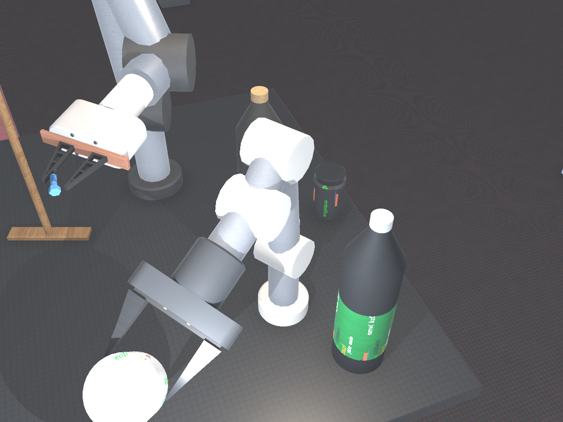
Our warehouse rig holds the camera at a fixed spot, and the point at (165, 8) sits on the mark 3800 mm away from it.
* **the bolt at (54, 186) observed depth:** 684 mm
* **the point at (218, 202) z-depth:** 718 mm
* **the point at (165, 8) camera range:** 3800 mm
